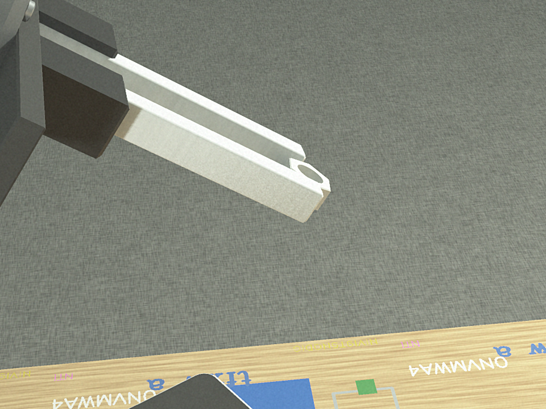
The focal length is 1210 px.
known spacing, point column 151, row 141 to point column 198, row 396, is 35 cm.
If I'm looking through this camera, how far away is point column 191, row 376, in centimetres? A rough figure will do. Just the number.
58
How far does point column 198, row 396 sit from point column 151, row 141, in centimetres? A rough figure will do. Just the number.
35
